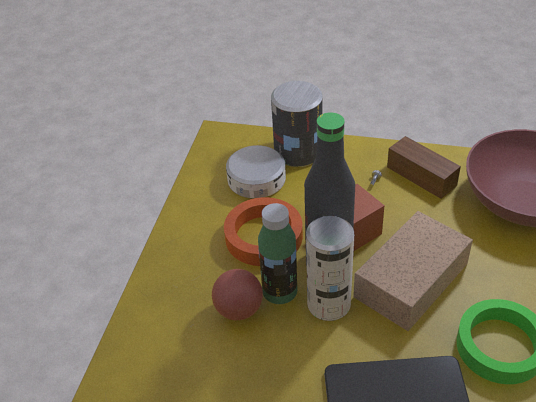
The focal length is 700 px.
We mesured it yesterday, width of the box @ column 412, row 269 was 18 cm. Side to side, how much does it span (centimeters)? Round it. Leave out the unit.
18

